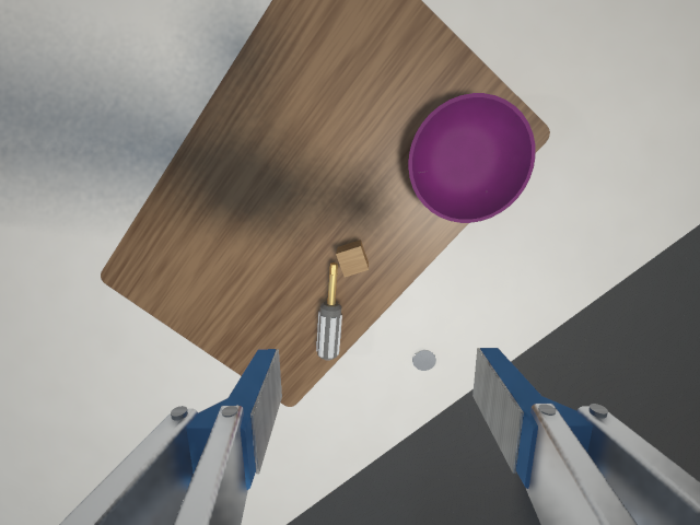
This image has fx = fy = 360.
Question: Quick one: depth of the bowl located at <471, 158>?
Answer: Close to 31.3 cm.

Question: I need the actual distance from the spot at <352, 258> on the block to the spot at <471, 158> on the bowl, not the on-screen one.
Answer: Estimated: 13.6 cm.

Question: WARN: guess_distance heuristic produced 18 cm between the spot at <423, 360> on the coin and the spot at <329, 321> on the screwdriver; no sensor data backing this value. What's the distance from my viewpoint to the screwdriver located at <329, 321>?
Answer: Maybe 34.7 cm.

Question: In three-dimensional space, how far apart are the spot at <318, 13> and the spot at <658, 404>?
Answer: Roughly 175.2 cm in a straight line.

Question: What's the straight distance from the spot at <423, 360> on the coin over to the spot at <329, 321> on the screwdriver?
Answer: 11.3 cm

